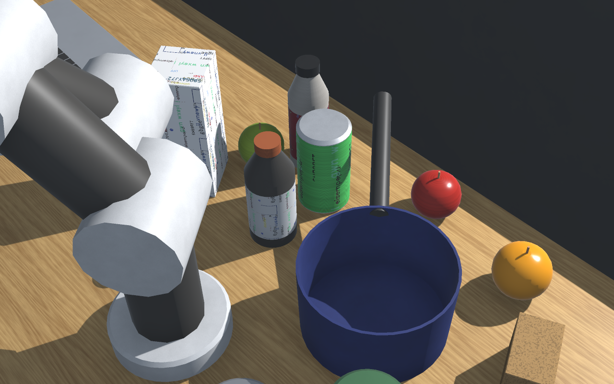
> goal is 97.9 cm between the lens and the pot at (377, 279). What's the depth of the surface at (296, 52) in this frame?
152.2 cm
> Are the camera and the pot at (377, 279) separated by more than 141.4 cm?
no
